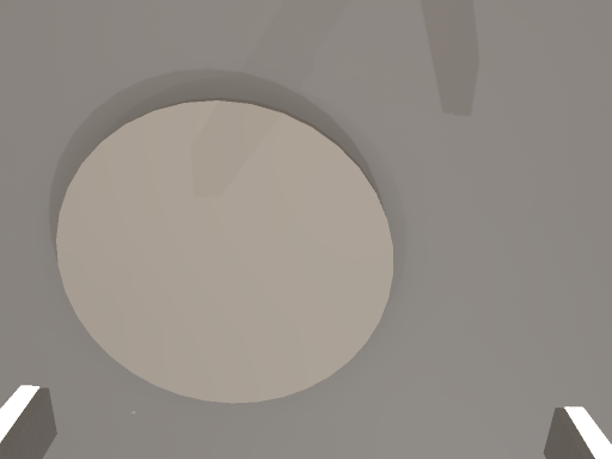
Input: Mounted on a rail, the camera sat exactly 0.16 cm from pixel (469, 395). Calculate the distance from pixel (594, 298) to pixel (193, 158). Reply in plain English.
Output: Around 0.11 metres.
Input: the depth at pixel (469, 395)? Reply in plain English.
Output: About 0.16 metres, going by the photo. Is 0.16 cm a typo?
